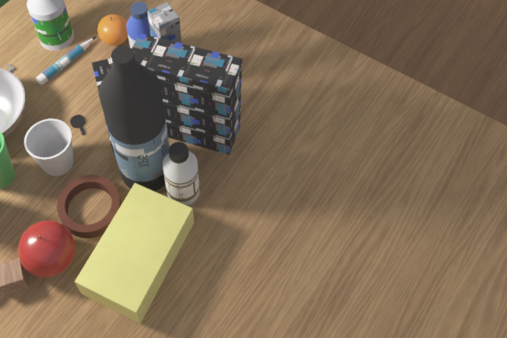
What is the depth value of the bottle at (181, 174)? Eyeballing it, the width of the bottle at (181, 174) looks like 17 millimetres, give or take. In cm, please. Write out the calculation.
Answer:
Actual size ≈ 5.1 cm
Endpoints: (164, 175), (197, 172)
Size in the image = √((197 - 164)² + (175 - 172)²) = 33 px
Focal length ≈ 640 px
Distance = focal length × actual size / size in the image = 640 × 5.1 / 33 = 98.9 cm
